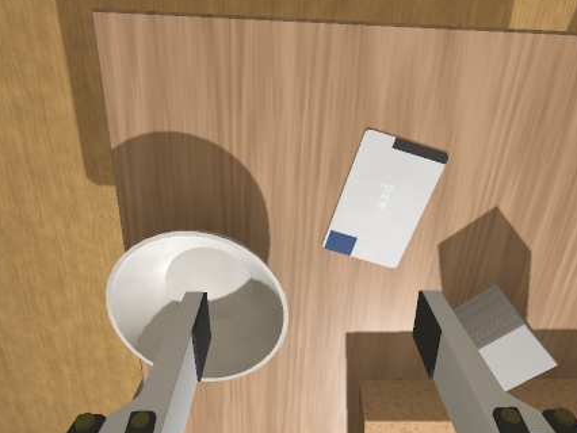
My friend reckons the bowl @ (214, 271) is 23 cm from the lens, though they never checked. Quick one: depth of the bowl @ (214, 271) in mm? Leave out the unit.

287

